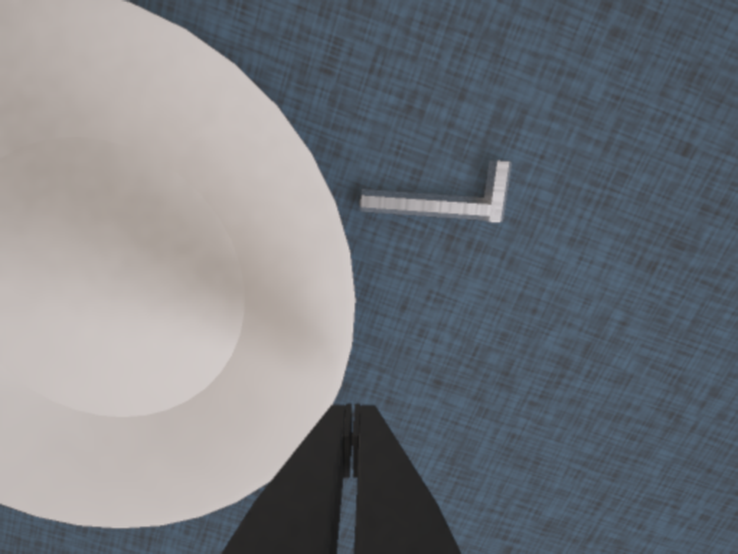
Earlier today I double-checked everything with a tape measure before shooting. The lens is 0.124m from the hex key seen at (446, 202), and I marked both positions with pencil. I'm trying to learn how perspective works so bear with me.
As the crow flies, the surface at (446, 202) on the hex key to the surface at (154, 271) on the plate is 0.088m.
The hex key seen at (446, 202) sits 0.124m from the camera.
